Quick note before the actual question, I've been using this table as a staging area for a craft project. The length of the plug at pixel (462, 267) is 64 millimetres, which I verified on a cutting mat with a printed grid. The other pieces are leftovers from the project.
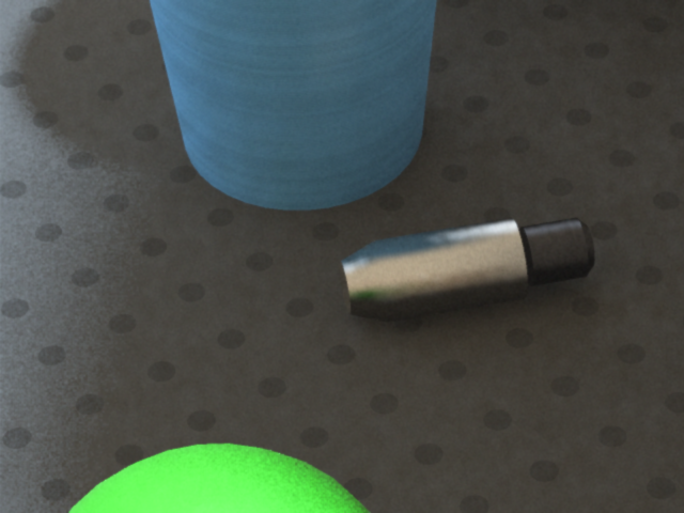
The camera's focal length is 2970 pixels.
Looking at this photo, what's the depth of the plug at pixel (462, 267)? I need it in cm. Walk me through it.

True size = 6.4 cm (from the question)
Endpoints: (342, 288), (593, 244)
Size in pixels = √((593 − 342)² + (288 − 244)²) = 255 px
Distance = focal length × true size / size in pixels = 2970 × 6.4 / 255 = 74.5 cm
